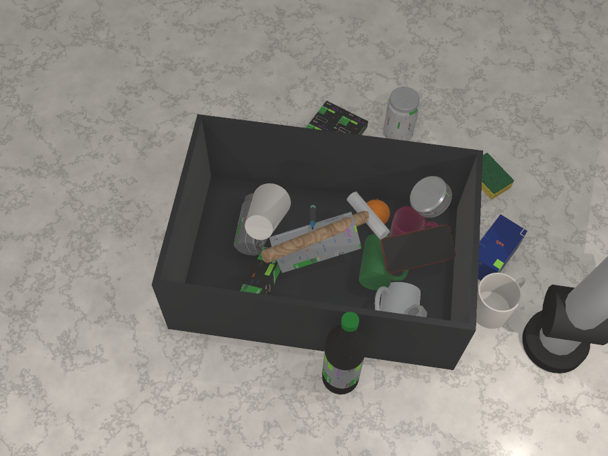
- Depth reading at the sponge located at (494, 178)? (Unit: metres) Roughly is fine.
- about 1.8 m
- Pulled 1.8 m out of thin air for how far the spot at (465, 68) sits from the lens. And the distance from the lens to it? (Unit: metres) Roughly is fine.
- about 2 m
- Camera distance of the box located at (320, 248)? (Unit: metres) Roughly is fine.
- about 1.6 m
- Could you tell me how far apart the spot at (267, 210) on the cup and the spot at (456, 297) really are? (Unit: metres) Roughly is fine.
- about 0.4 m
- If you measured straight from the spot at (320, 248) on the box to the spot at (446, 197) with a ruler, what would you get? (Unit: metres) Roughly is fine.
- about 0.3 m
